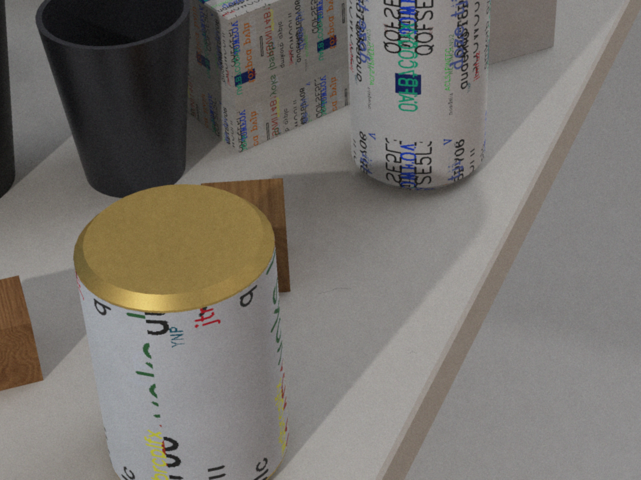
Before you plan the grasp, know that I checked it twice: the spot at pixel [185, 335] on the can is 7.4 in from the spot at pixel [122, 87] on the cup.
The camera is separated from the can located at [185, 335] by 17.9 in.
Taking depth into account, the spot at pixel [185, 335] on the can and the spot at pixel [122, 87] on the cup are 7.4 in apart.
